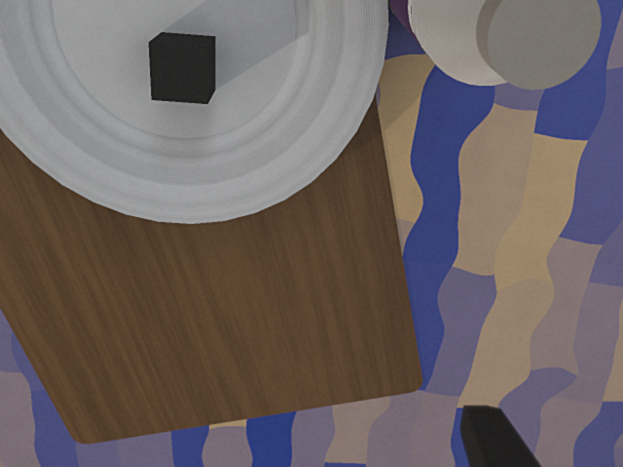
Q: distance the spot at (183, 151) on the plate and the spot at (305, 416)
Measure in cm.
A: 21.9cm
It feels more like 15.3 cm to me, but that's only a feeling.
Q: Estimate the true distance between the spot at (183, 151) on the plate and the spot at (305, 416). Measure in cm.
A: 21.9cm
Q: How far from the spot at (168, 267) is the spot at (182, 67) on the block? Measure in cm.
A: 13.8cm
